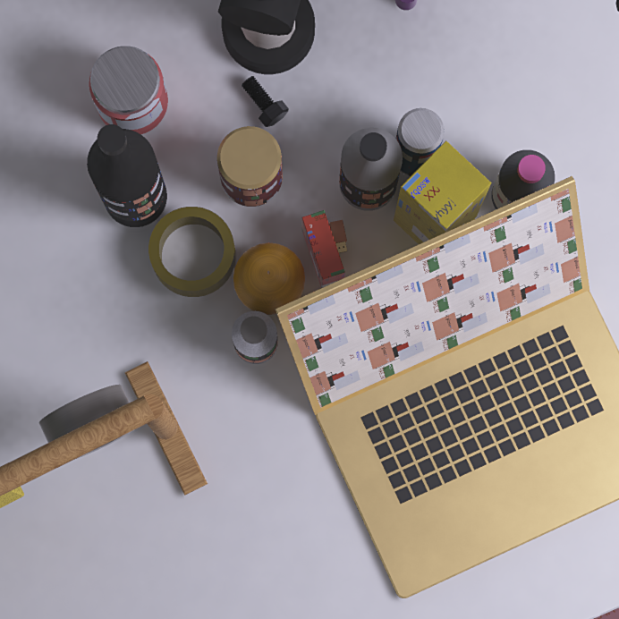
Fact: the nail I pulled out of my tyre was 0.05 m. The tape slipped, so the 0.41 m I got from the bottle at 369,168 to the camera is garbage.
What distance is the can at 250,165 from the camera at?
2.29 m
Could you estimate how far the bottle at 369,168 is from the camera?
2.24 m
